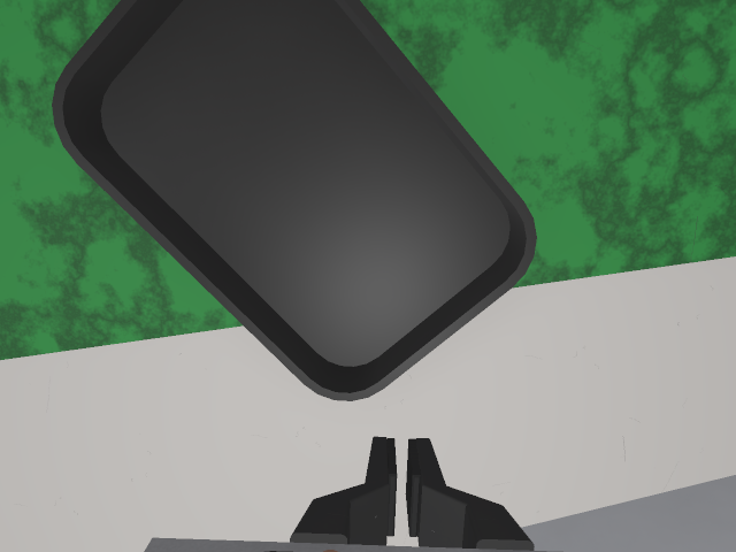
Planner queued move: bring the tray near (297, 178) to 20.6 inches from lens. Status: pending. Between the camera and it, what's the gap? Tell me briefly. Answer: In camera coordinates, the tray near (297, 178) has a depth of 10.4 inches.
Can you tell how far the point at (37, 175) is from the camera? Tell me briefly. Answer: Along the camera's viewing axis, the point at (37, 175) is 10.6 inches out.
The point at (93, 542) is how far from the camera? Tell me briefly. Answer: The depth of the point at (93, 542) is 13.5 inches.
